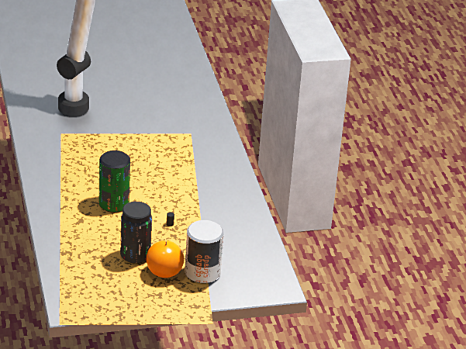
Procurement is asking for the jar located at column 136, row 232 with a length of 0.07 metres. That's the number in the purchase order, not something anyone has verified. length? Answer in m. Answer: 0.13 metres.
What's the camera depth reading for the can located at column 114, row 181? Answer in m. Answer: That's 3.31 metres.
